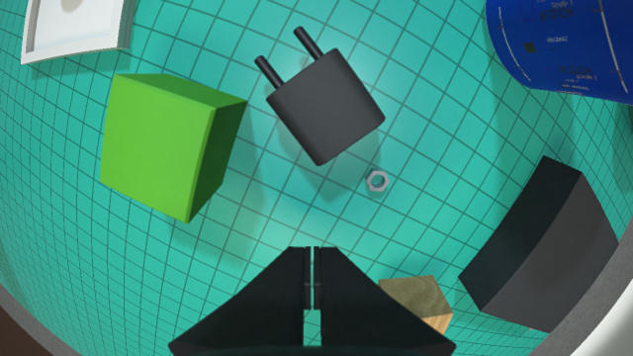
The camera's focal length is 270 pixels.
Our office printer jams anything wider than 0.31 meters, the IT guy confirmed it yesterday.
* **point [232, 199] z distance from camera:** 0.13 meters.
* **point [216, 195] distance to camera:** 0.13 meters.
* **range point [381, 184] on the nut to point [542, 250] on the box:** 0.1 meters.
